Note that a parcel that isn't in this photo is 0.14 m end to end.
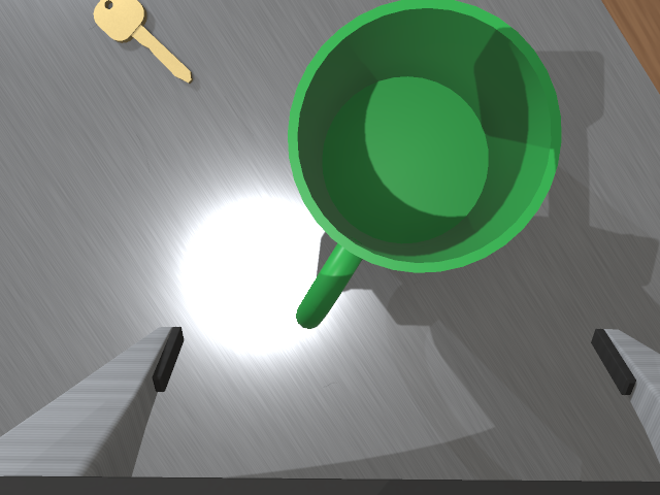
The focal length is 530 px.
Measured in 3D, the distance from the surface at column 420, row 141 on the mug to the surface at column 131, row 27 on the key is 0.142 m.
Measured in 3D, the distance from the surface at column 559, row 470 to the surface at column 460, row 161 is 0.152 m.
